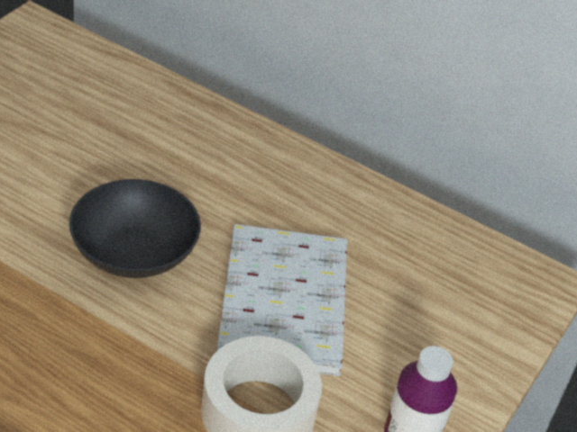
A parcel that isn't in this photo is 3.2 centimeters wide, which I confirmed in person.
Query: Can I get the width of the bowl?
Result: For the bowl, the width is 13.9 centimeters.
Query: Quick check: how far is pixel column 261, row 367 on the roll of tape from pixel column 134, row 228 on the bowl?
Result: As the crow flies, pixel column 261, row 367 on the roll of tape to pixel column 134, row 228 on the bowl is 24.4 centimeters.
